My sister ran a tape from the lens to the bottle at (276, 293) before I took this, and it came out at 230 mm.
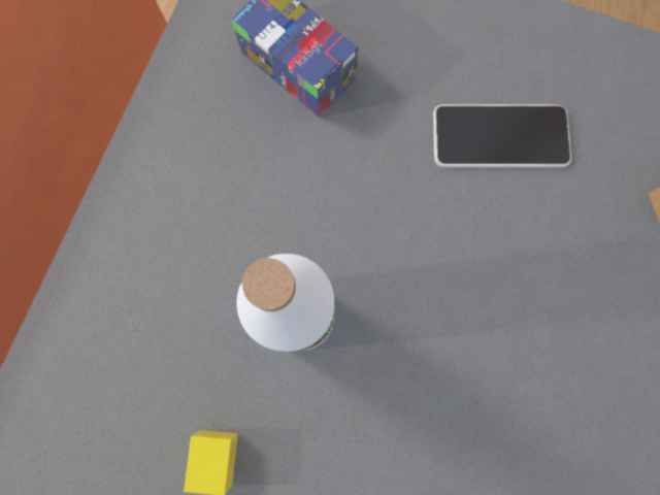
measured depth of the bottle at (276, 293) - 230 mm
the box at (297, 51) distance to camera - 441 mm
